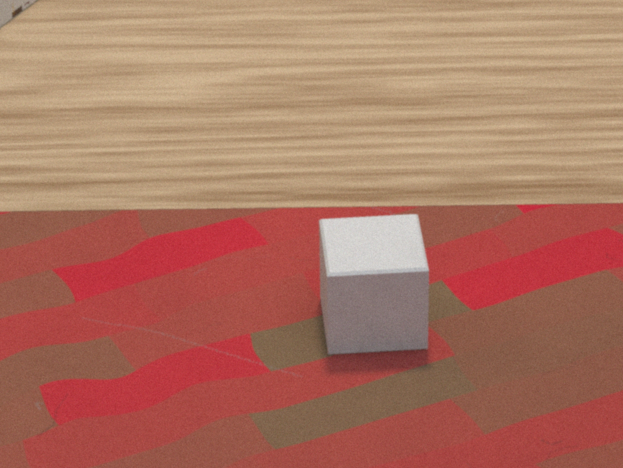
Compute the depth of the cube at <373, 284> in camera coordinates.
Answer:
711 mm
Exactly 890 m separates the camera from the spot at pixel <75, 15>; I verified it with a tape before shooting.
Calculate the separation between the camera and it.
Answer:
That 890 m doesn't fit this picture. I'd estimate 888 mm.
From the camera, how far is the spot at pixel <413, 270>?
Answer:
710 mm
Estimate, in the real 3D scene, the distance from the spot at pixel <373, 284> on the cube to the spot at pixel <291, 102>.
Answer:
141 mm
